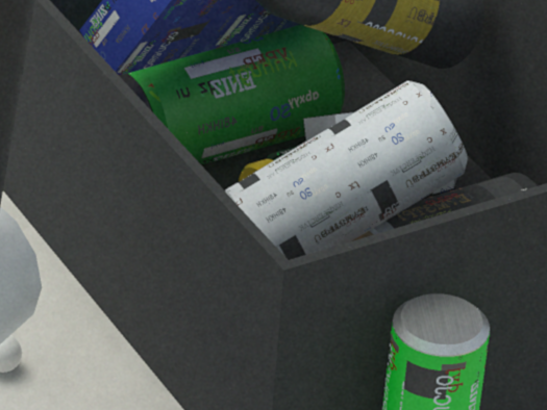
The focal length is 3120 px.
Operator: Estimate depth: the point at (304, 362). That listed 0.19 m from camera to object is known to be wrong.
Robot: 1.73 m
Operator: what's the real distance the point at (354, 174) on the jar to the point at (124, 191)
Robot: 0.14 m
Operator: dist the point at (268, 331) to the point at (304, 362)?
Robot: 0.03 m
